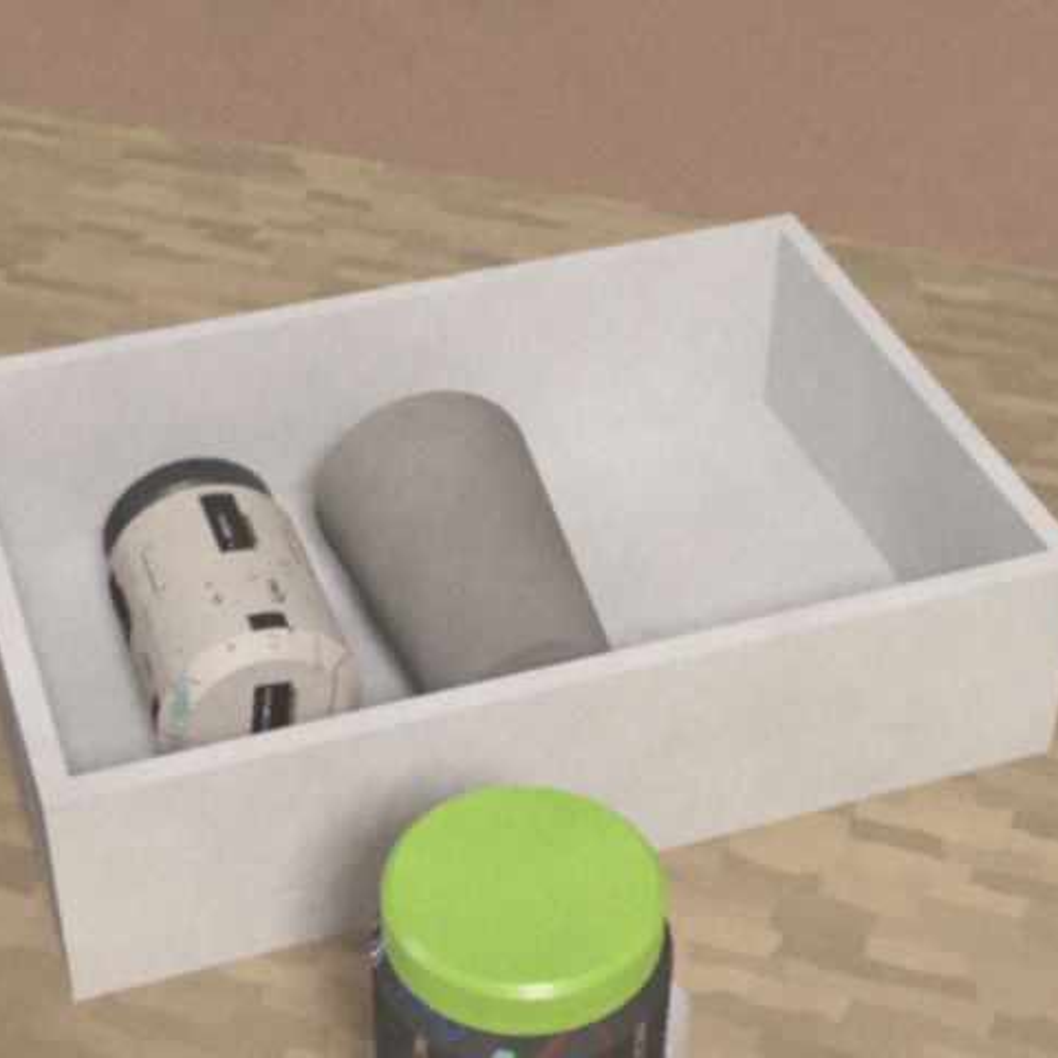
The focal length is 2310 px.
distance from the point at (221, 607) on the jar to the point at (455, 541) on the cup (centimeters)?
7.1 cm
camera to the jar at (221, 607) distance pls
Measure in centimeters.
65.8 cm
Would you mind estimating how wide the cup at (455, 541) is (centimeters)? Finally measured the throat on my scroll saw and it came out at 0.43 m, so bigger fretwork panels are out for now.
6.5 cm
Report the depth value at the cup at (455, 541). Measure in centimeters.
67.5 cm
